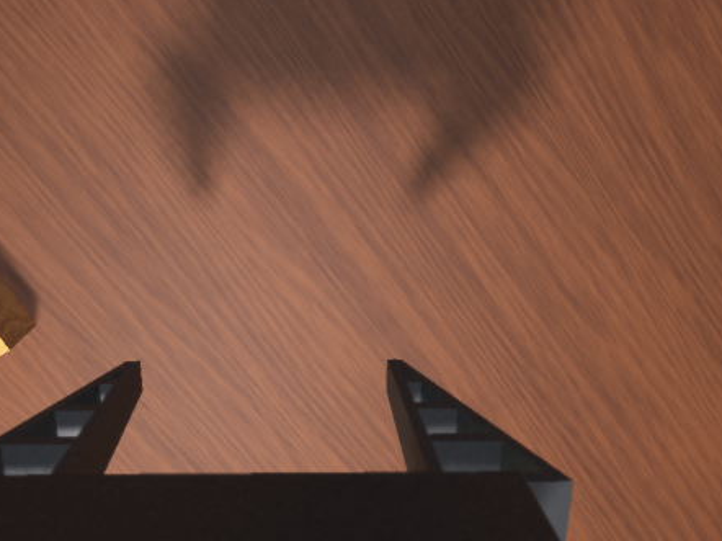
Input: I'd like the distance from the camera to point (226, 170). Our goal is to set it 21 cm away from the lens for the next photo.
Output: 19.2 cm
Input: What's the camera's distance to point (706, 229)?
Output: 21.9 cm
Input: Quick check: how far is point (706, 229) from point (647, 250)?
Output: 2.2 cm
